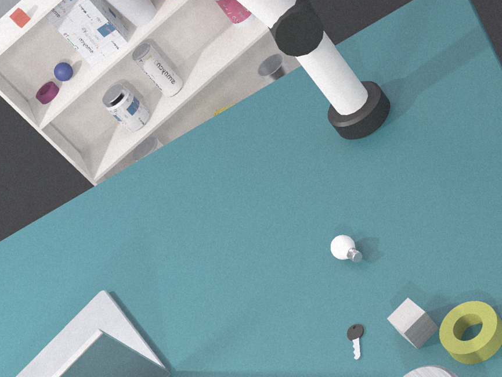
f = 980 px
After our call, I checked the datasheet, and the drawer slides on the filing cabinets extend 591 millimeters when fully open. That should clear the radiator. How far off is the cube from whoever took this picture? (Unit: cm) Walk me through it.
Real size ~ 4.4 cm
Endpoints: (397, 308), (428, 338)
Size in pixels = sqrt((428 - 397)**2 + (338 - 308)**2) = 43 px
Depth = focal length * real size / size in pixels = 980 * 4.4 / 43 = 100.3 cm
